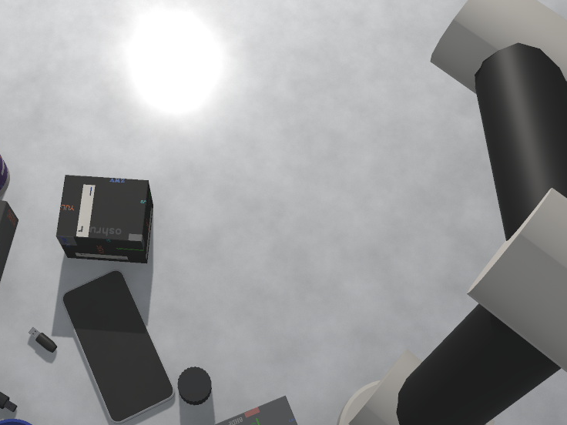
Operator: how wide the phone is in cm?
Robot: 7.6 cm
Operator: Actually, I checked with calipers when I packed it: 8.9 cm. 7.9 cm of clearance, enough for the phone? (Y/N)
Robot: N
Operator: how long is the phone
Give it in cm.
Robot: 18.3 cm
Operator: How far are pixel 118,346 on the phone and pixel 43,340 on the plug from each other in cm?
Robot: 9.7 cm
